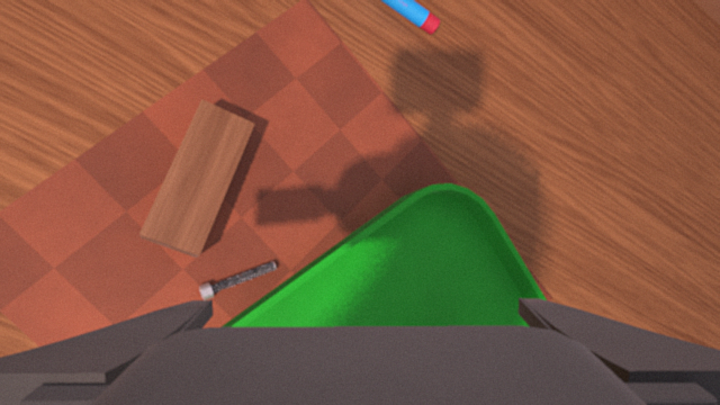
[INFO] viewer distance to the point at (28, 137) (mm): 255
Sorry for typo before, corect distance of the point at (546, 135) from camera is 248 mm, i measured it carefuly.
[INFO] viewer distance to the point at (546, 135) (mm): 248
